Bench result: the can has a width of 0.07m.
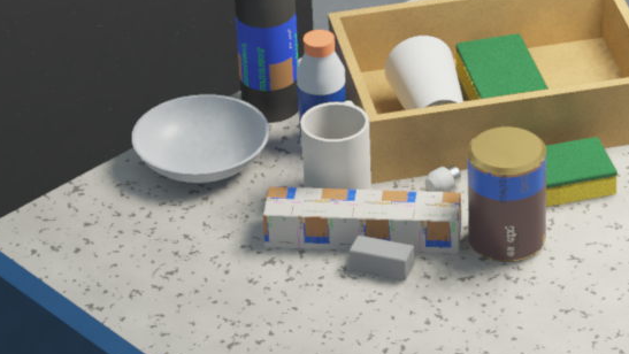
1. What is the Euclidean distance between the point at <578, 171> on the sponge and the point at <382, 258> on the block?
The direct distance between the point at <578, 171> on the sponge and the point at <382, 258> on the block works out to 0.22m.
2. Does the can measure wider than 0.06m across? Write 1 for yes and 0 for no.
1
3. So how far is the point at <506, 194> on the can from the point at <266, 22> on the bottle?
Taking depth into account, the point at <506, 194> on the can and the point at <266, 22> on the bottle are 0.33m apart.
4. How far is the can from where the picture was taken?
The z-distance from the camera to the can is 2.65m.
